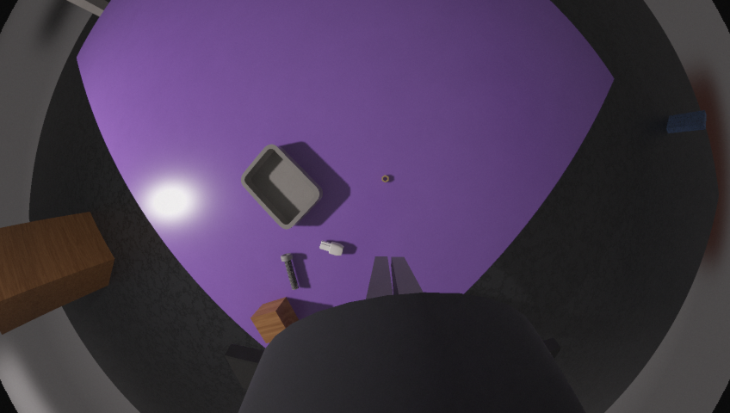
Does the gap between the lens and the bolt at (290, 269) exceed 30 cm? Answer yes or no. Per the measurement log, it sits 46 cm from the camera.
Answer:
yes
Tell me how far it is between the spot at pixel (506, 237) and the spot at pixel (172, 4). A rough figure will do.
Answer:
Measured point to point, the spot at pixel (506, 237) and the spot at pixel (172, 4) are 110 cm apart.
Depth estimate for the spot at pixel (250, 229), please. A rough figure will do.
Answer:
Seen from the camera, the spot at pixel (250, 229) lies at a depth of 47 cm.
